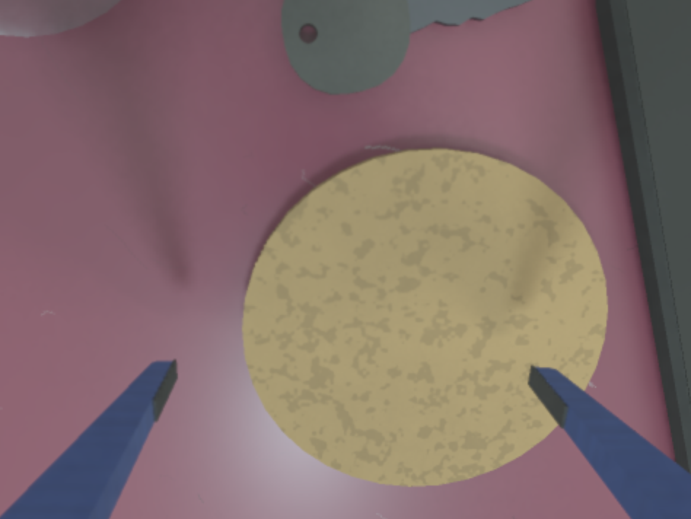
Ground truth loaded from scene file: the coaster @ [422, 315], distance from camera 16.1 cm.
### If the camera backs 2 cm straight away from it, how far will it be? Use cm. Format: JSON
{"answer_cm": 18.1}

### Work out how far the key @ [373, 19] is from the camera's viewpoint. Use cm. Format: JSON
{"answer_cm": 13.3}

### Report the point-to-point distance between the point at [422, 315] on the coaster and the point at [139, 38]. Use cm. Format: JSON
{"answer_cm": 12.4}

